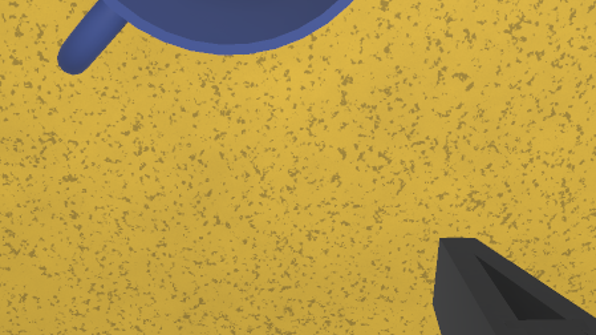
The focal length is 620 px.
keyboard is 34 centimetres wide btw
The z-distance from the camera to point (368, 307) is 32.2 centimetres.
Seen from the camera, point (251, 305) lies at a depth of 31.7 centimetres.
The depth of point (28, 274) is 30.1 centimetres.
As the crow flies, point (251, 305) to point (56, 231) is 10.3 centimetres.
